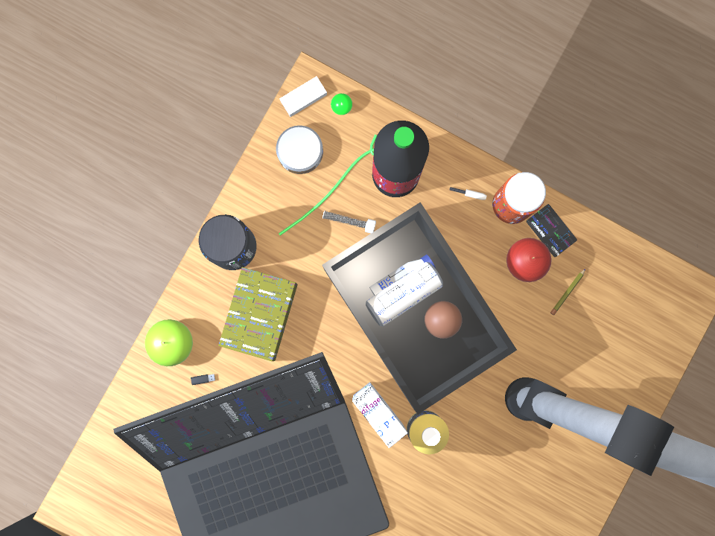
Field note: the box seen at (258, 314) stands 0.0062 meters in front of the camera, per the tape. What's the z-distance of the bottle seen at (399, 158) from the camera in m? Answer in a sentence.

That's 1.44 meters.

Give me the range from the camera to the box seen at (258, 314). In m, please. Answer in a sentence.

About 1.63 meters, going by the photo. Is 0.0062 meters a typo?

